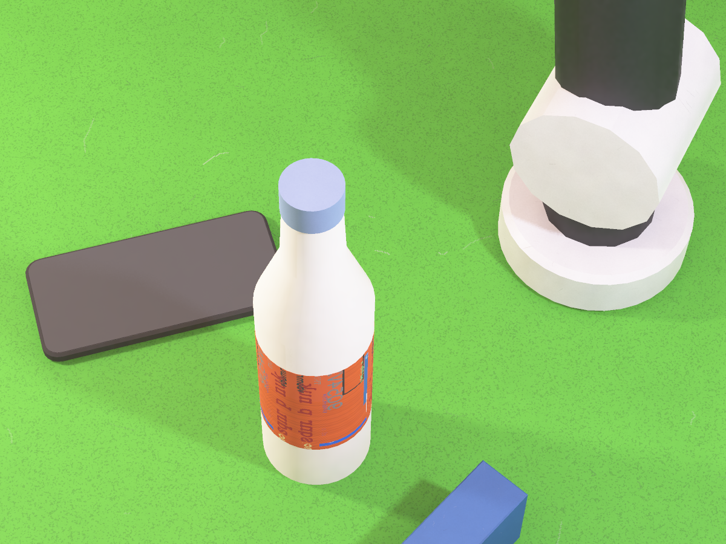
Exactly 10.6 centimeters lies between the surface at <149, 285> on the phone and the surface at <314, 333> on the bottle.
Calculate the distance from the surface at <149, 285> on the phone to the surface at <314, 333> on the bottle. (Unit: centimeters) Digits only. 10.6
